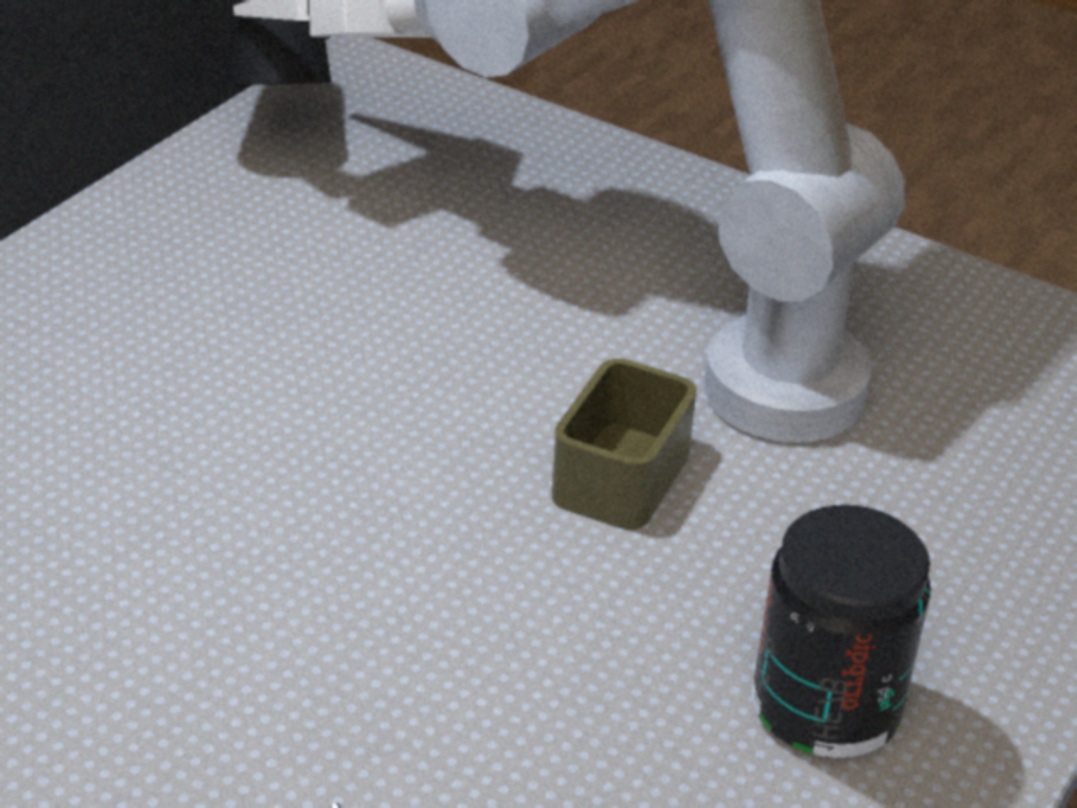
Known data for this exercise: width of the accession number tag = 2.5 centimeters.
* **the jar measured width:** 8.2 centimeters.
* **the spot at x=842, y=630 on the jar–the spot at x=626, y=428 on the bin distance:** 31.5 centimeters.
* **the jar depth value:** 101.8 centimeters.
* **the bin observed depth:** 129.8 centimeters.
